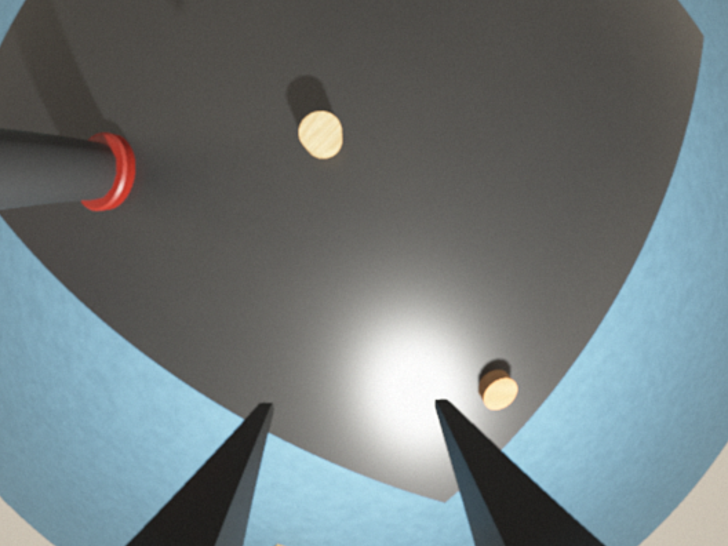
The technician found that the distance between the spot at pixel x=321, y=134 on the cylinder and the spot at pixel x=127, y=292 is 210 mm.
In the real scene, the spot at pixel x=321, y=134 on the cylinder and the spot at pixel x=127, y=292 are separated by 210 mm, point to point.
